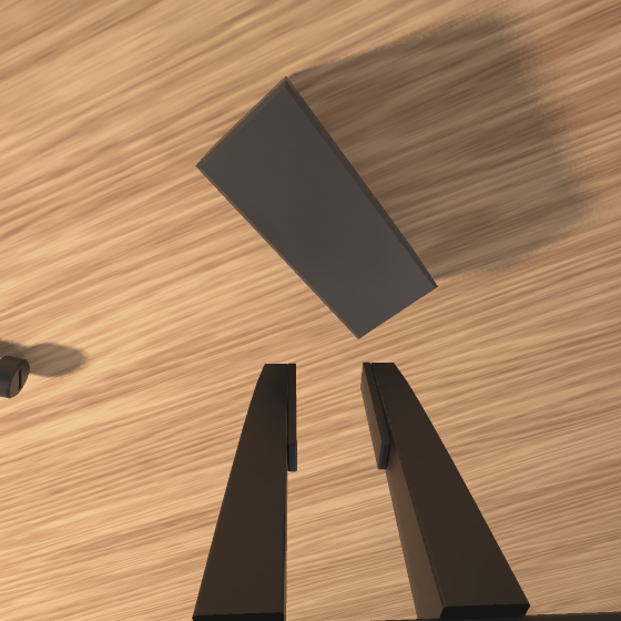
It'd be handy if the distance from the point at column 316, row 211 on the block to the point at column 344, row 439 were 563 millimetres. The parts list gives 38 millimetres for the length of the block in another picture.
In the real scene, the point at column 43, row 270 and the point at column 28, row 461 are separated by 132 millimetres, point to point.
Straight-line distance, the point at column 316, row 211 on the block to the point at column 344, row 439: 156 millimetres.
